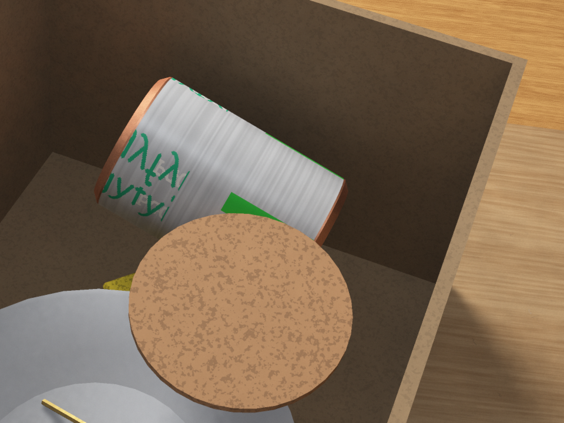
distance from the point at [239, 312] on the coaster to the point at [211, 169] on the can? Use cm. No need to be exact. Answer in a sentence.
The distance is about 8cm.
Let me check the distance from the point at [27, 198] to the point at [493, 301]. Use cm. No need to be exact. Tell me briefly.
Around 28cm.
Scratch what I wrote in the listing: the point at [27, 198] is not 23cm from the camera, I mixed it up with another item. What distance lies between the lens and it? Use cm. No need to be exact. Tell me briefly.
Around 70cm.
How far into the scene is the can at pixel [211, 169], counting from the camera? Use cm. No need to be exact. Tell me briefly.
Depth: 57cm.
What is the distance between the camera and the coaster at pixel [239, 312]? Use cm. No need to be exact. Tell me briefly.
53cm, roughly.
